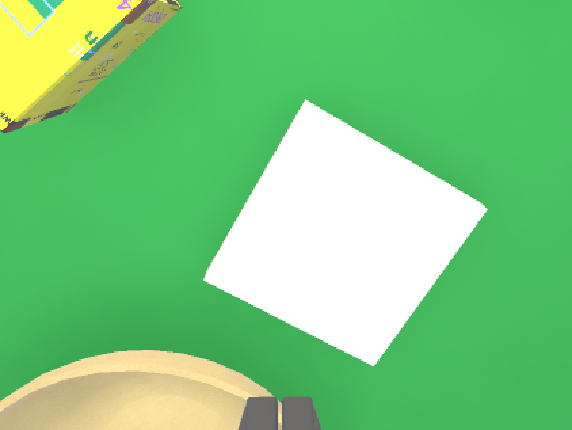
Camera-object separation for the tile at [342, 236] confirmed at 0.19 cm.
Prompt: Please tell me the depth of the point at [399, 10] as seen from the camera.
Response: Approximately 19.4 cm

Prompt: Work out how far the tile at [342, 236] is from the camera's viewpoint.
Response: About 21.3 cm, going by the photo. Is 0.19 cm a typo?

